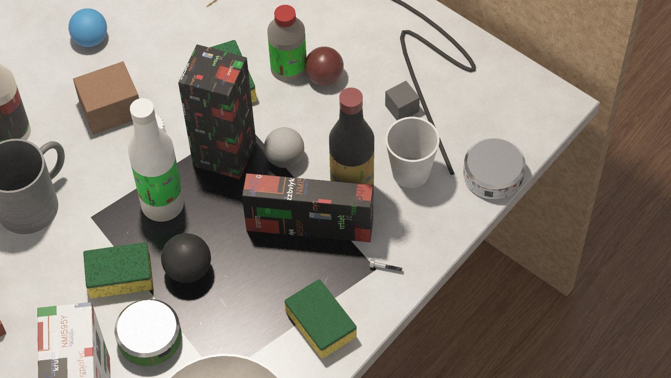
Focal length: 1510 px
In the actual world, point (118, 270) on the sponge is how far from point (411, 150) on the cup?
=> About 0.44 meters apart.
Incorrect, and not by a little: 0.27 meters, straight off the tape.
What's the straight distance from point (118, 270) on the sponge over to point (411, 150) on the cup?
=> I get 0.27 meters.
